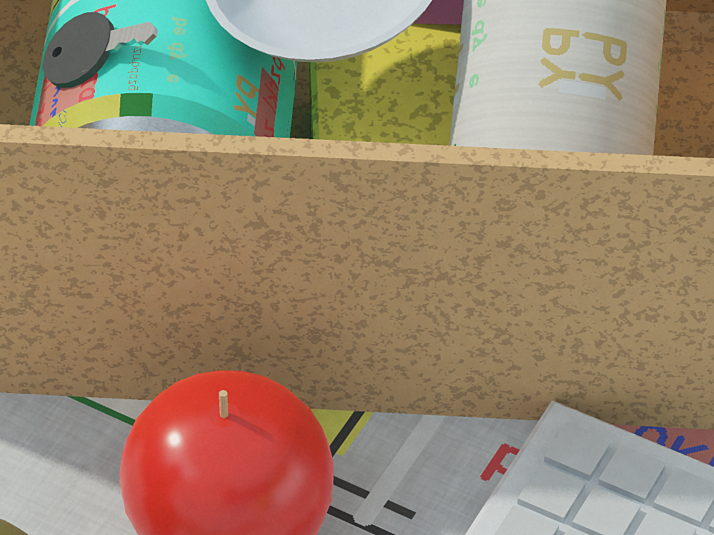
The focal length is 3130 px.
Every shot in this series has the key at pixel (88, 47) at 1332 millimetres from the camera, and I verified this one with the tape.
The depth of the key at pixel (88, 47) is 1332 millimetres.
